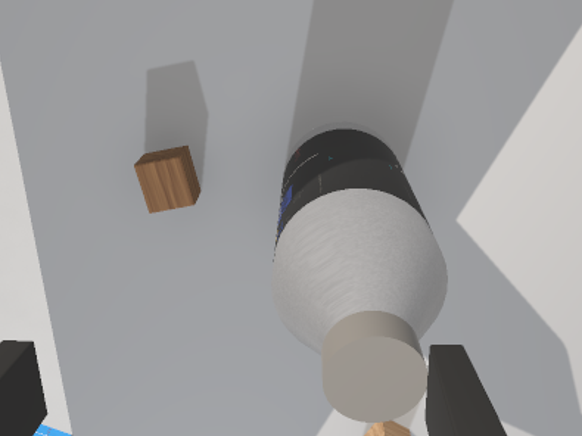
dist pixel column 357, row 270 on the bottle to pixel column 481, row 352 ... 22 cm
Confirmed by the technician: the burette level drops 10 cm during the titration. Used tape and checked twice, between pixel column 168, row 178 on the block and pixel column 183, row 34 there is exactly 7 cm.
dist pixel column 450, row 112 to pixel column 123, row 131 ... 17 cm
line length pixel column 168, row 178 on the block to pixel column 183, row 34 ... 7 cm
